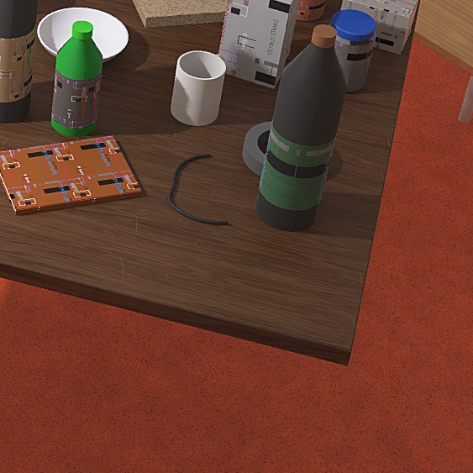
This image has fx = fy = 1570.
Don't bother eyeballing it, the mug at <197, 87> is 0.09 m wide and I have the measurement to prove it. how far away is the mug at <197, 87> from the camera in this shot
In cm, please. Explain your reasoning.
Actual span ≈ 9.0 cm (your figure)
Edge pixels: (174, 84), (221, 91)
Span in pixels = √((221 - 174)² + (91 - 84)²) = 48 px
Depth = focal length · actual span / span in pixels = 1570 · 9.0 / 48 = 294.4 cm
